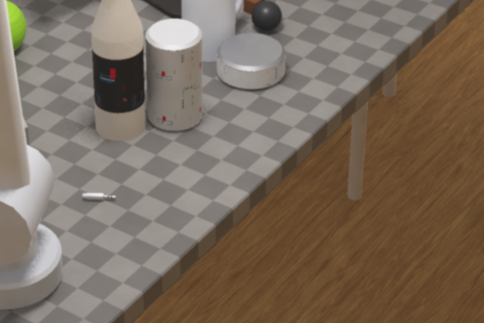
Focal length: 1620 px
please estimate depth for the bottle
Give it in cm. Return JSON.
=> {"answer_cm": 186}
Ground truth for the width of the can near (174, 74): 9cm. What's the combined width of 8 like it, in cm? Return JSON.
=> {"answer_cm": 72}
